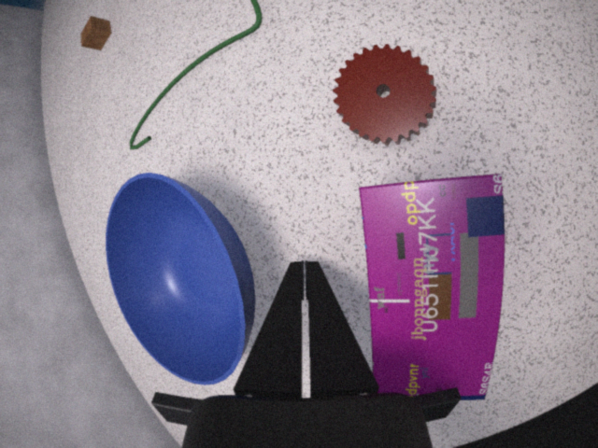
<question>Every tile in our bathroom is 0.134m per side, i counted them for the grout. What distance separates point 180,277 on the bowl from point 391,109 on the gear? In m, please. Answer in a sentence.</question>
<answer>Between point 180,277 on the bowl and point 391,109 on the gear, the distance is 0.203m.</answer>
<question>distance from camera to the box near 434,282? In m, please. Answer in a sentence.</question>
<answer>The distance from the camera to the box near 434,282 is 0.087m.</answer>
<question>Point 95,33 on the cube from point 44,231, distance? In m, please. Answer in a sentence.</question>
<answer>The distance from point 95,33 on the cube to point 44,231 is 0.349m.</answer>
